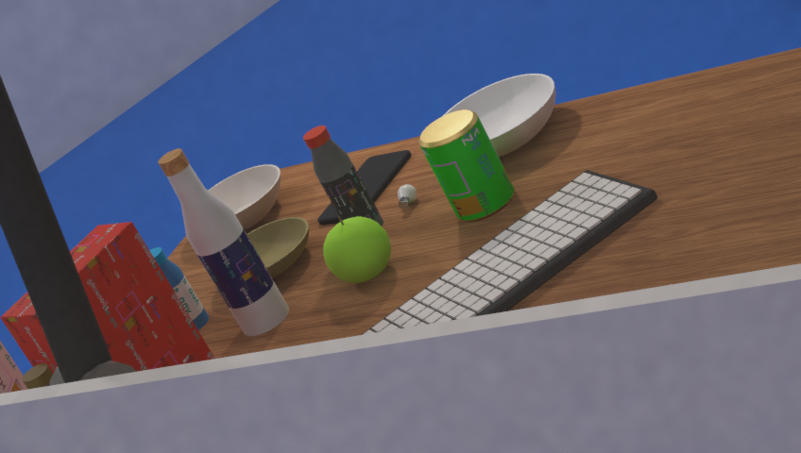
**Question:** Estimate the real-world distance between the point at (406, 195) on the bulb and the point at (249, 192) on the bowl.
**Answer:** ~0.33 m

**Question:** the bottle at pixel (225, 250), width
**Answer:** ~0.06 m

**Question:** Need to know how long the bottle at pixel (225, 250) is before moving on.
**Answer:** ~0.24 m

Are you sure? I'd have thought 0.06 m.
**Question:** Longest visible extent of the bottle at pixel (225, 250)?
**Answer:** ~0.24 m

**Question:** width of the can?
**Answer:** ~0.07 m

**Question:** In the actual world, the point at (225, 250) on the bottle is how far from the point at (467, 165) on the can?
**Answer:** ~0.29 m

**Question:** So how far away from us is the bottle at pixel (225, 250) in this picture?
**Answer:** ~2.05 m

